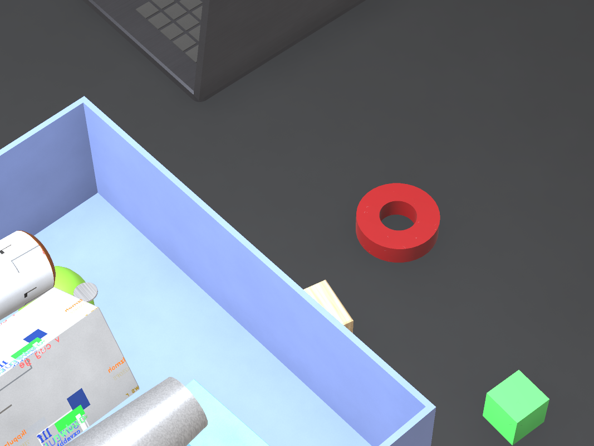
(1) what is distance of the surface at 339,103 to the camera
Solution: 142.8 centimeters.
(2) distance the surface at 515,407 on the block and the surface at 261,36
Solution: 42.7 centimeters.
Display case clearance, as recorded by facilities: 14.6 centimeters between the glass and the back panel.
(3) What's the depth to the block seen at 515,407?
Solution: 119.2 centimeters.
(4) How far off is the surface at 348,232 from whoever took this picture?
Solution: 133.7 centimeters.
